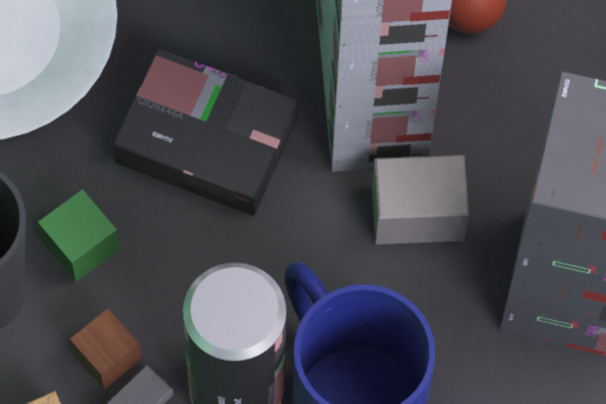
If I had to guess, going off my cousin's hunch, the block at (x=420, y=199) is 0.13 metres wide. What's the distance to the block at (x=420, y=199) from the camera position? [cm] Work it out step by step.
Actual size ≈ 5.2 cm
Endpoints: (372, 201), (466, 197)
Apparent size = sqrt((466 - 372)^2 + (201 - 197)^2) = 94 px
Focal length ≈ 2710 px
Distance = focal length * actual size / apparent size = 2710 * 5.2 / 94 = 149.9 cm
